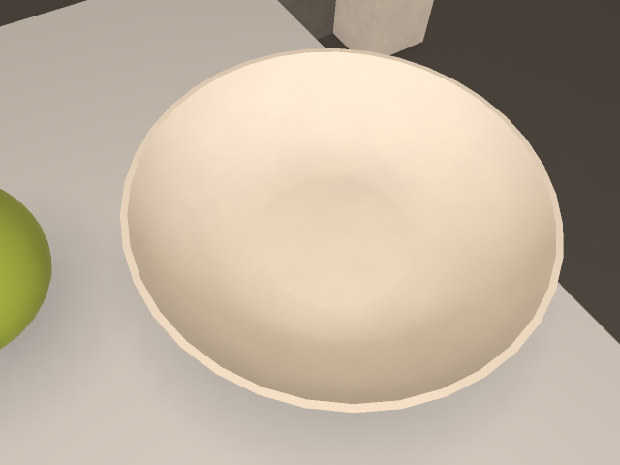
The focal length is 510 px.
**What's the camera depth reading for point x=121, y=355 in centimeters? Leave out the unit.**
23.2

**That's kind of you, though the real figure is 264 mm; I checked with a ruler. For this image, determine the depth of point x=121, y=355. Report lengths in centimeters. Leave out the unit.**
26.4

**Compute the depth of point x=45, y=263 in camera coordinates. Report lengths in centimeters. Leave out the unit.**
24.5

